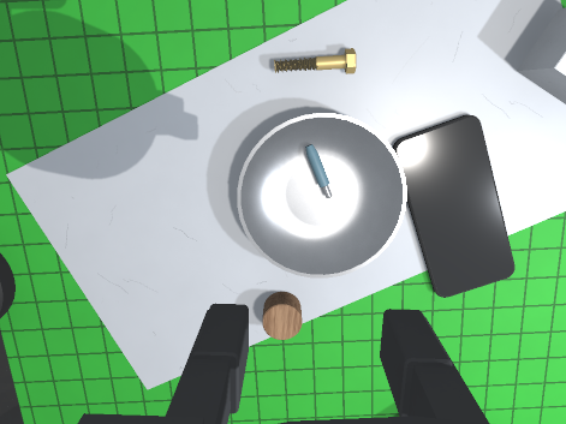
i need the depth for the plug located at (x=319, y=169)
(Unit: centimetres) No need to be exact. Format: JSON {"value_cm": 34}
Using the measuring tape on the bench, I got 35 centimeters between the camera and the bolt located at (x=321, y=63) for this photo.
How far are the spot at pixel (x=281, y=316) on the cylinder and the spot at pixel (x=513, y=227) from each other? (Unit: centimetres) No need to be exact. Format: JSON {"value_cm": 23}
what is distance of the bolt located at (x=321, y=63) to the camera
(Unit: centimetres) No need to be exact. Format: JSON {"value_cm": 35}
